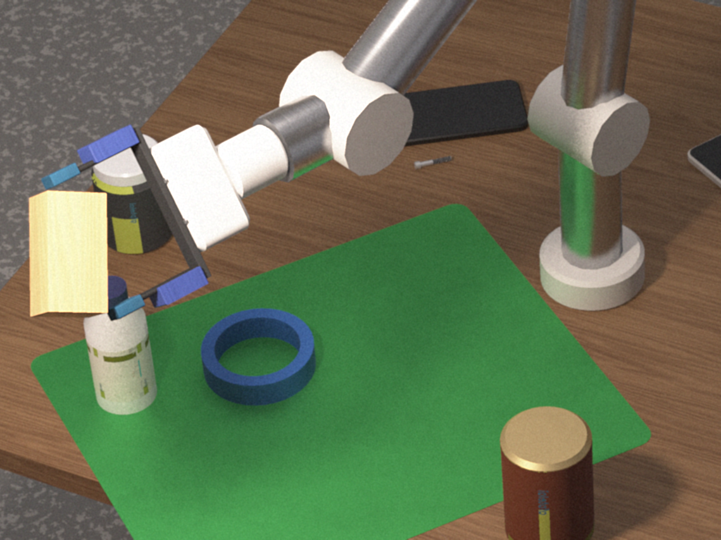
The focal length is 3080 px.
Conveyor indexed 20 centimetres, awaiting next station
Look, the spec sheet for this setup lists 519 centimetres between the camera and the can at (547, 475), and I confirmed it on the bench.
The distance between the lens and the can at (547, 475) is 519 centimetres.
